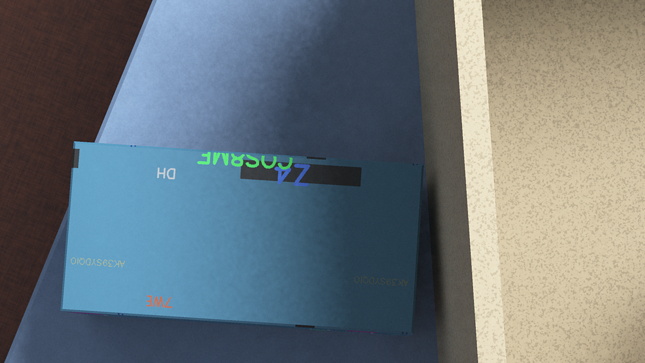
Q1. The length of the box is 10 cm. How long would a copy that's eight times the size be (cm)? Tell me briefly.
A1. It works out to 80 cm.

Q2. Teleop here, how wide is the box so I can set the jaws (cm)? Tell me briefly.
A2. In reality, the box is 4.9 cm wide.

